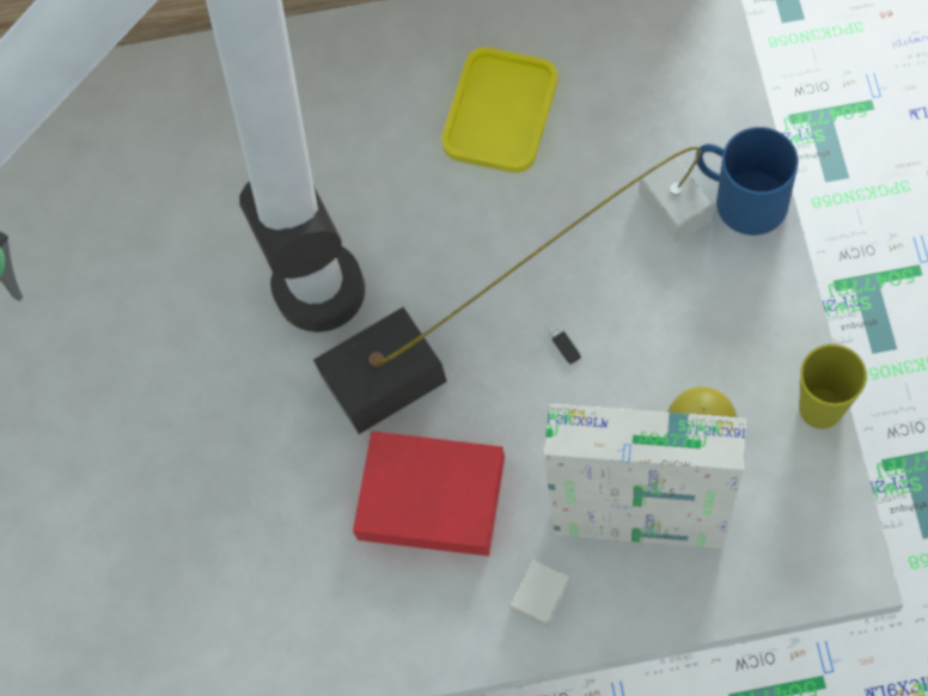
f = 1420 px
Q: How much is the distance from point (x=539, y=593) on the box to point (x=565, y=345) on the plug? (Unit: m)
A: About 0.32 meters
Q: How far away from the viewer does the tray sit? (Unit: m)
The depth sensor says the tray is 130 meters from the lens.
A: About 1.82 meters, going by the photo. Is 130 meters a typo?
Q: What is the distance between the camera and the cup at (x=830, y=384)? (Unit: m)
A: About 1.69 meters
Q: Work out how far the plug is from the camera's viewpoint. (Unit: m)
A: About 1.72 meters
